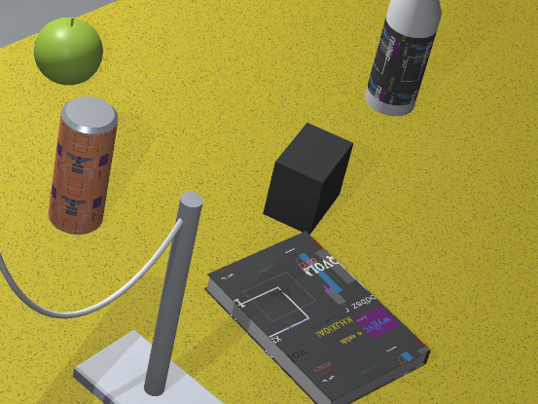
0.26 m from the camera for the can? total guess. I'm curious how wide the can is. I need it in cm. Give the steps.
Depth ≈ 158.5 cm
Opposite edges: (55, 161), (110, 169)
Size in pixels = sqrt((110 - 55)^2 + (169 - 161)^2) = 56 px
Focal length ≈ 1700 px
Actual size = depth * size in pixels / focal length = 158.5 * 56 / 1700 = 5.2 cm
